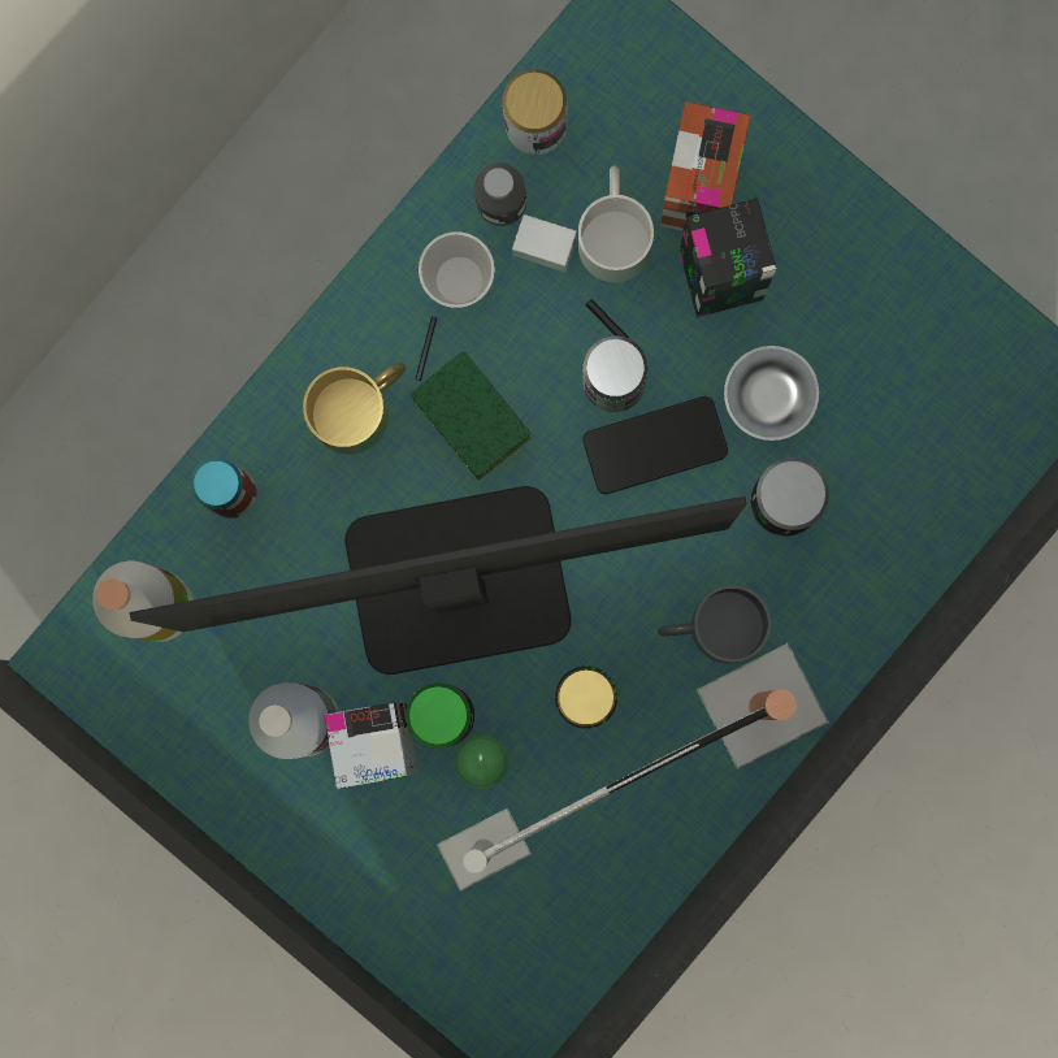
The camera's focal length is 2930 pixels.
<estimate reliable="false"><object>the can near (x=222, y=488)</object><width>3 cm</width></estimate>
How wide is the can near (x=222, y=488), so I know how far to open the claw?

5 cm

